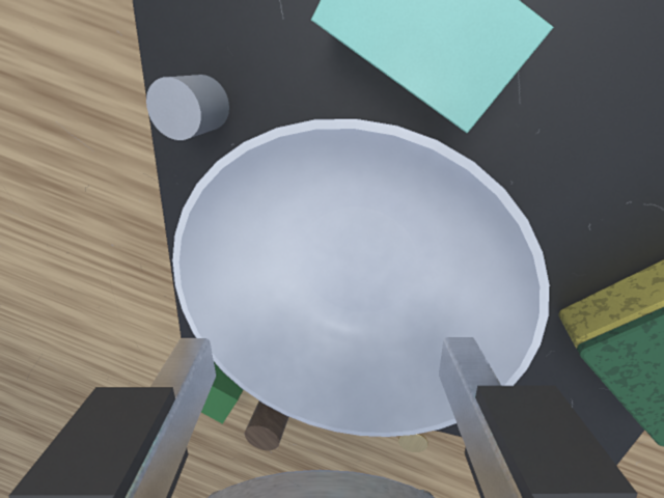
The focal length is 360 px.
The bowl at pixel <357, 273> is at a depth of 19.5 cm.
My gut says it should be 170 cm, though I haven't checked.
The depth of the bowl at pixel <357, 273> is 19.5 cm.
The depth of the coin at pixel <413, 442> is 25.3 cm.
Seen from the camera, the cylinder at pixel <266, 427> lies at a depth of 21.5 cm.
